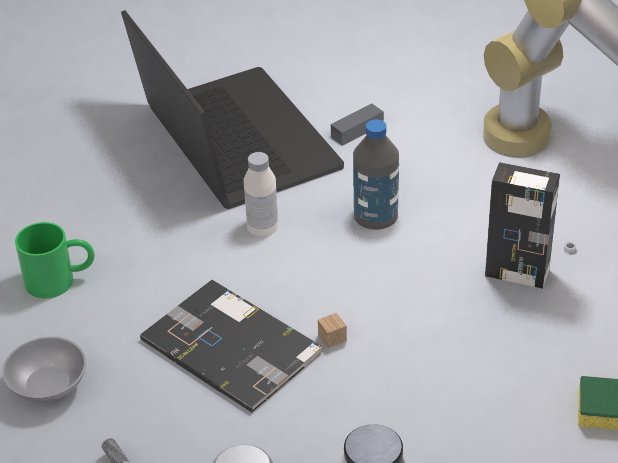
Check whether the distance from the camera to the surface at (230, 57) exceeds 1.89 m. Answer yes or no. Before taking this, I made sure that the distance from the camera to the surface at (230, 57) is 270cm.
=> yes
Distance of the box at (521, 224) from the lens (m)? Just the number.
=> 2.14
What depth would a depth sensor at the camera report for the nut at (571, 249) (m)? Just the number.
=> 2.26
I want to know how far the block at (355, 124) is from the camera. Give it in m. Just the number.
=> 2.49
